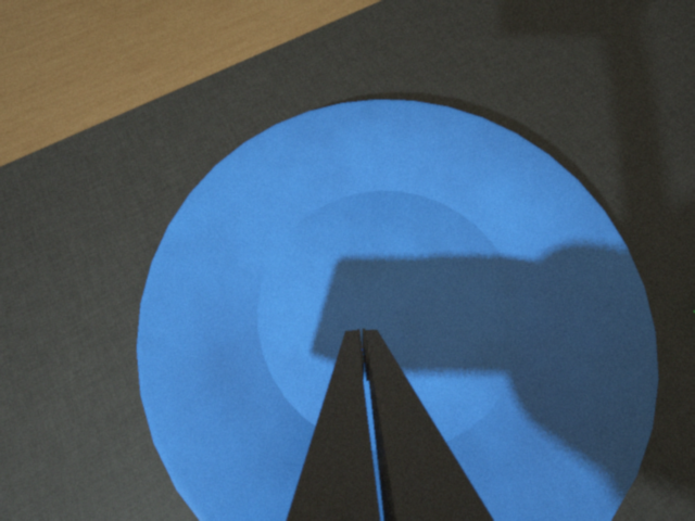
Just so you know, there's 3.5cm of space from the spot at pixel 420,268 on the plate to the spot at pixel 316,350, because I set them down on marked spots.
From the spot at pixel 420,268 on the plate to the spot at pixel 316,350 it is 3.5cm.
